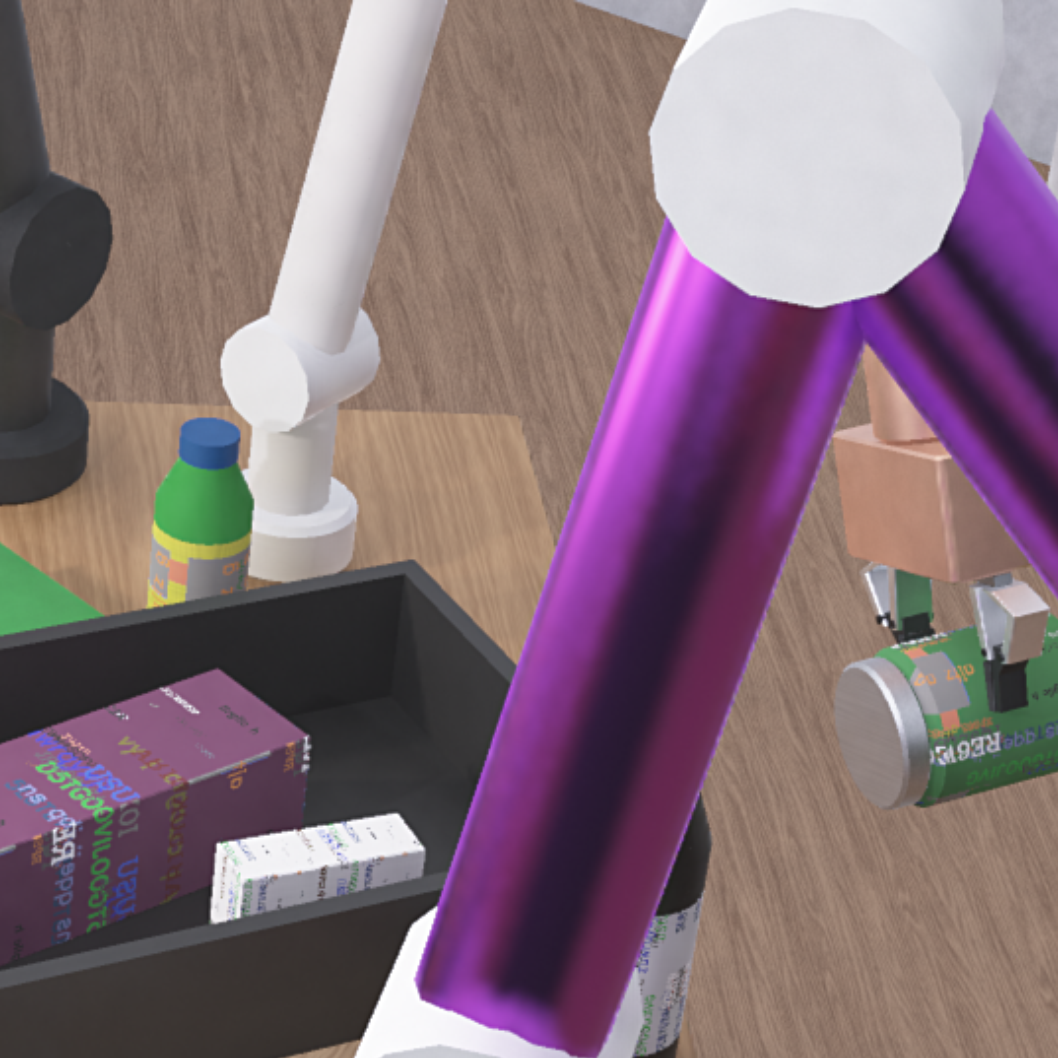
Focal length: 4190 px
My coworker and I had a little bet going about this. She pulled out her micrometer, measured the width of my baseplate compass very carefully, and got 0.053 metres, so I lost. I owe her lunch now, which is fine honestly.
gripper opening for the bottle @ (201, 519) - 0.05 metres
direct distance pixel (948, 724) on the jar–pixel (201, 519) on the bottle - 0.39 metres
